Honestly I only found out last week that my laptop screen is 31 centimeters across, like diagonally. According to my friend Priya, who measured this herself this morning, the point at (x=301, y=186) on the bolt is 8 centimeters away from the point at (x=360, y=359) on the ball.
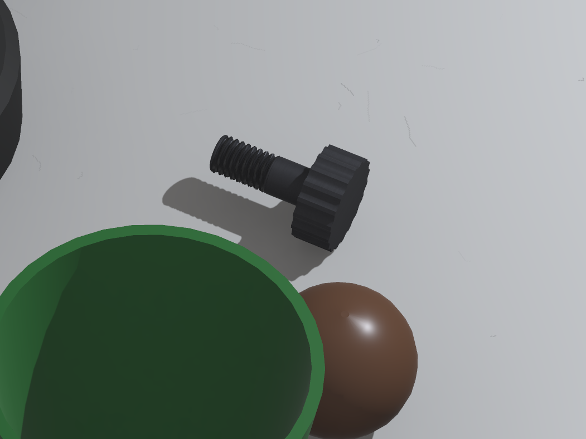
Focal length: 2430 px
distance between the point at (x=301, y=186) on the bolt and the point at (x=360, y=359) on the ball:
8 centimeters.
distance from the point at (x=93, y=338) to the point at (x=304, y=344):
6 centimeters.
